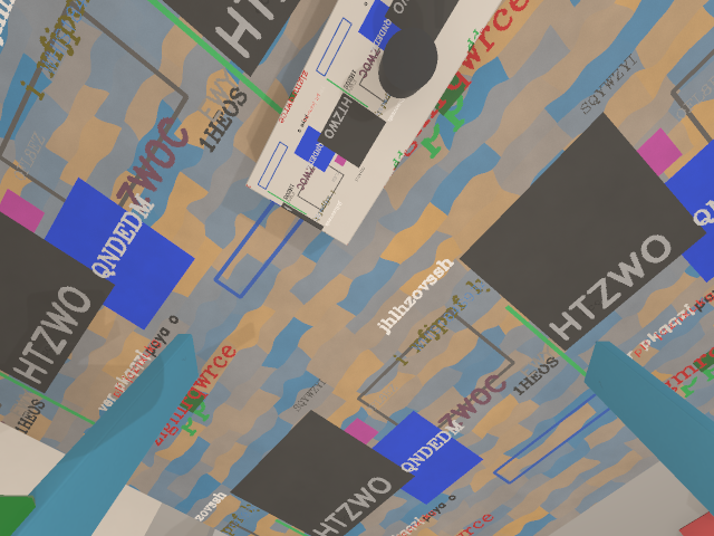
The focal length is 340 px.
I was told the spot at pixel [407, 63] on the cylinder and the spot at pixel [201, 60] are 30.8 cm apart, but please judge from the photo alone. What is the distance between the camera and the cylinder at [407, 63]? Close to 18.2 cm.
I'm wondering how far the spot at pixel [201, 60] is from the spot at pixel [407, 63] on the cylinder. 16.3 cm
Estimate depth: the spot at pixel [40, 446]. 107.2 cm or so.
